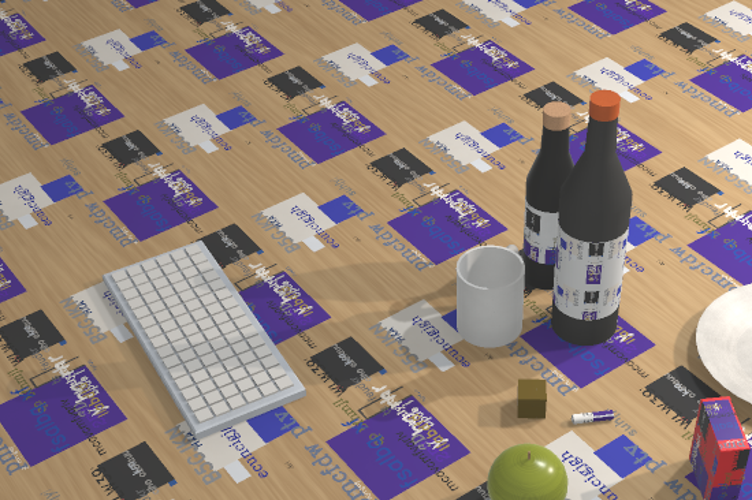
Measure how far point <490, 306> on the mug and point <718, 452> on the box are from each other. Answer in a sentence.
The vector from point <490, 306> on the mug to point <718, 452> on the box has a length of 0.318 metres.
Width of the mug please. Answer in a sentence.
The true width of the mug is 0.073 metres.
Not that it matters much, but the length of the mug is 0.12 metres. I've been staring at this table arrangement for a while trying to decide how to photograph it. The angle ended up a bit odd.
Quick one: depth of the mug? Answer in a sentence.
Relative to the camera, the mug sits at a depth of 1.434 metres.
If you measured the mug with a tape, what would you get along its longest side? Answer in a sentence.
Along its longest axis, the mug measures 0.12 metres.
